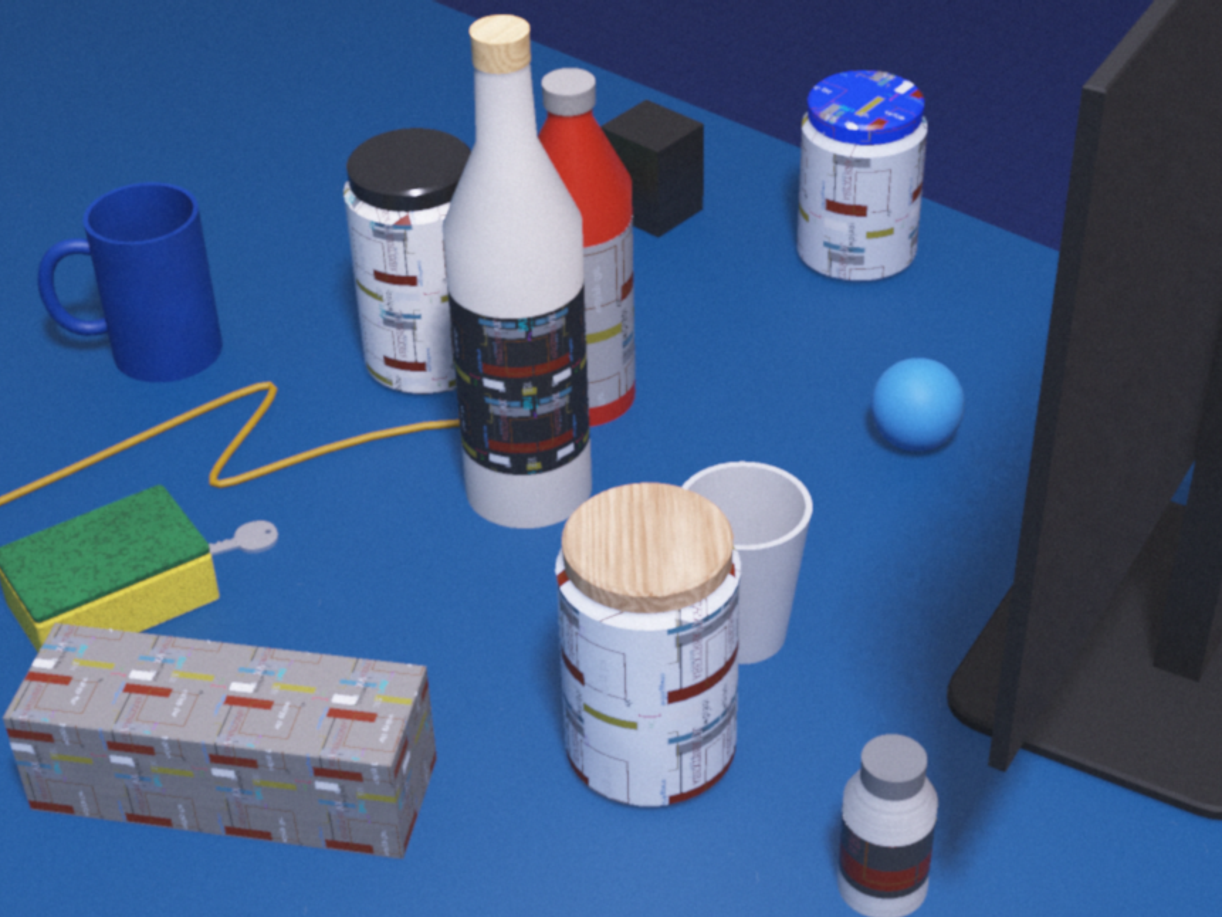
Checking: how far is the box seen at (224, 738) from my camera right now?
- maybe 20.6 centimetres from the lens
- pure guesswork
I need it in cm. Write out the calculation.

Physical size ≈ 21.4 cm
Opposite edges: (7, 708), (433, 765)
Apparent size = sqrt((433 - 7)^2 + (765 - 708)^2) = 430 px
Focal length ≈ 2120 px
Depth = focal length * physical size / apparent size = 2120 * 21.4 / 430 = 105.5 cm
